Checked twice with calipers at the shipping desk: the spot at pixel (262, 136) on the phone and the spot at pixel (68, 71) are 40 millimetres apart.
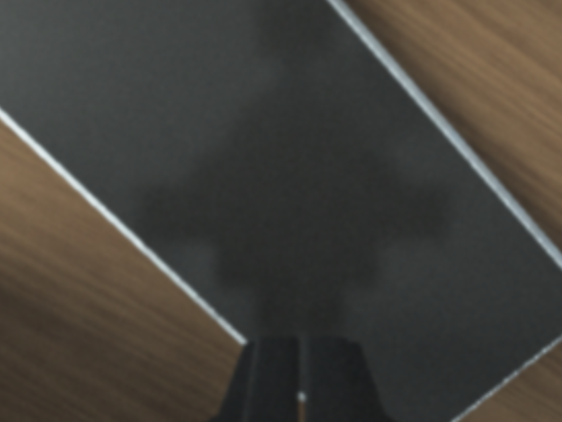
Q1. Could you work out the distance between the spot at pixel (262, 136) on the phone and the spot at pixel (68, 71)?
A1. 40 millimetres

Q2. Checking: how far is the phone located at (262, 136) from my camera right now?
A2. 116 millimetres

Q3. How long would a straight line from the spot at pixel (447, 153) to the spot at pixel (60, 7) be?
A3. 82 millimetres

